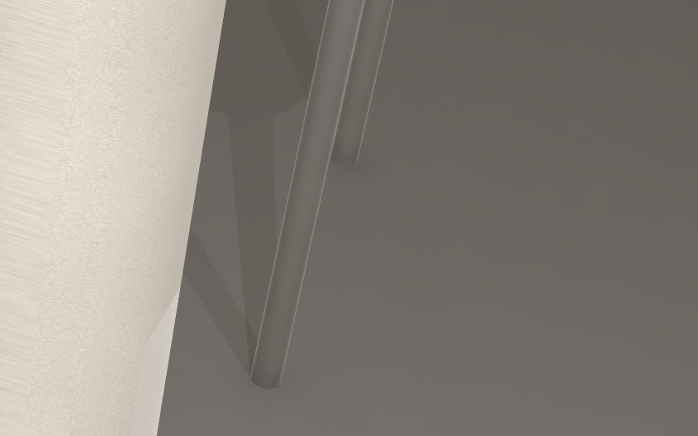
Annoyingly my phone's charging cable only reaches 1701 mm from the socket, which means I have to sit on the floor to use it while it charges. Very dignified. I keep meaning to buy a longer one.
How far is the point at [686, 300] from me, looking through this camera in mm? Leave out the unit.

2595

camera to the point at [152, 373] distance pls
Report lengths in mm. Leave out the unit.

732

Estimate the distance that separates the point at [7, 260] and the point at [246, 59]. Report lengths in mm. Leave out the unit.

2125

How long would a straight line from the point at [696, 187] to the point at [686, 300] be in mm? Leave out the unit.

207

